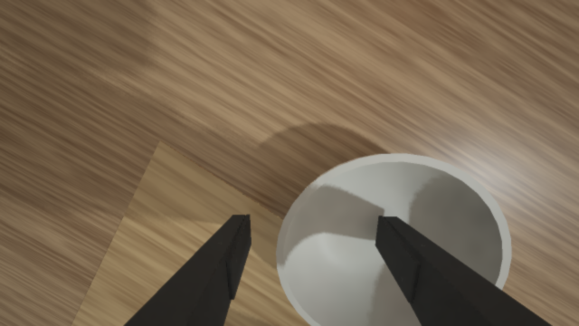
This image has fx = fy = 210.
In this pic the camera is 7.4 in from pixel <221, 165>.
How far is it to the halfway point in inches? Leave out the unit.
3.7
